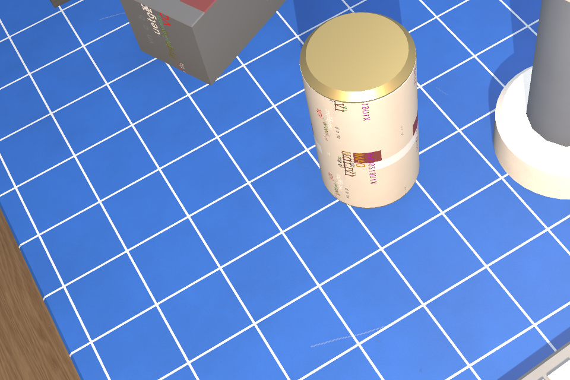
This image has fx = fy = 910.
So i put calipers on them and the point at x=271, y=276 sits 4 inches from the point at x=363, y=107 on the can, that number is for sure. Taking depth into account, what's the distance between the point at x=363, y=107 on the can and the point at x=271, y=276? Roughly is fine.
I'll go with the given 4 inches.
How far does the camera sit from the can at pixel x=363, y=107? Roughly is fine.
14 inches from the camera.
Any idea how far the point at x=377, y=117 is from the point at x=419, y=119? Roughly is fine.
I get 4 inches.
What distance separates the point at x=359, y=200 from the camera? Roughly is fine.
17 inches from the camera.
